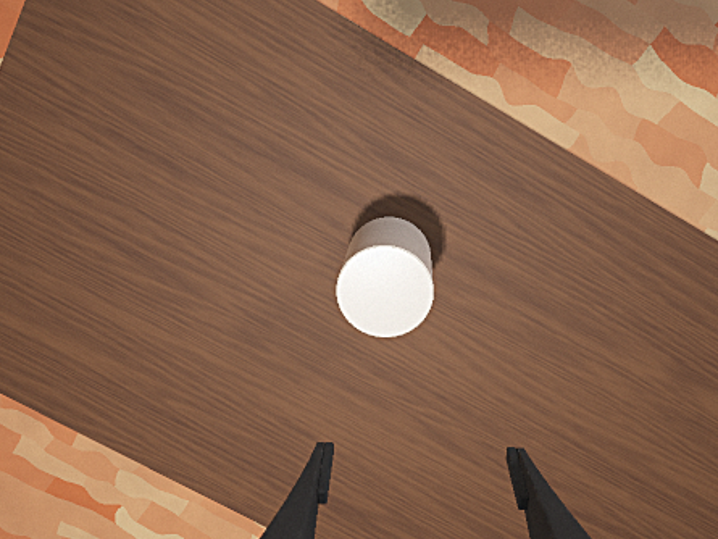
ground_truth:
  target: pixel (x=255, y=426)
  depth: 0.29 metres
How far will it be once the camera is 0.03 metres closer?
0.26 metres.
